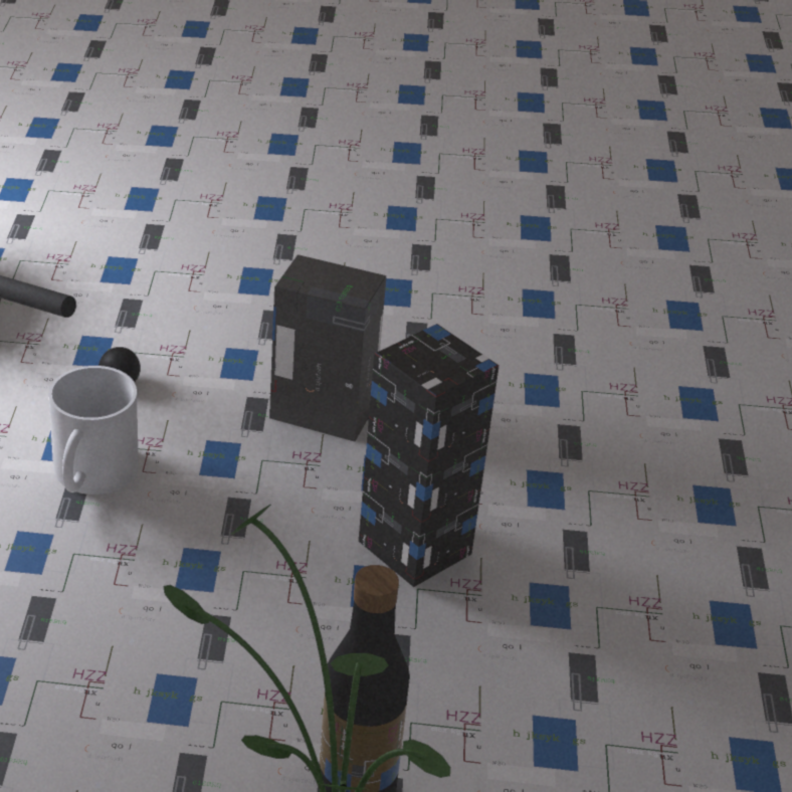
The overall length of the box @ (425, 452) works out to 0.7ft.
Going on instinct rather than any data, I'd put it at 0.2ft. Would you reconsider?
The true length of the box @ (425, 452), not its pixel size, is 0.7ft.
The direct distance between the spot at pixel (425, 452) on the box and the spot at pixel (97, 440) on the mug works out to 1ft.
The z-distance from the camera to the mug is 5ft.
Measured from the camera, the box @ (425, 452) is 4.5ft away.
